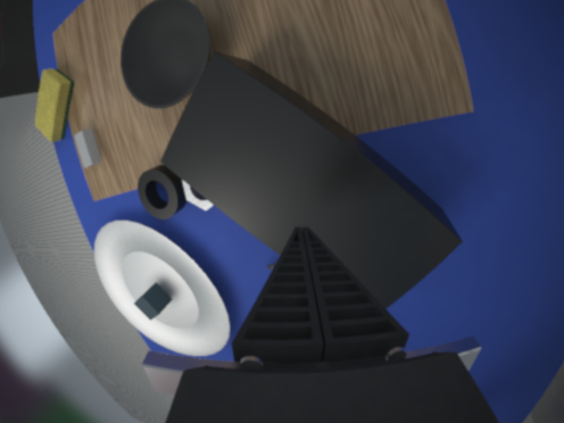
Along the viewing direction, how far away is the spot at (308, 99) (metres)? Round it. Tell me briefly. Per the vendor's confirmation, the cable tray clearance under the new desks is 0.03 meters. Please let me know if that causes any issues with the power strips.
Around 0.21 meters.
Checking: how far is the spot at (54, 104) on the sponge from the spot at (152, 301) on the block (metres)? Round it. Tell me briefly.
Roughly 0.29 meters in a straight line.
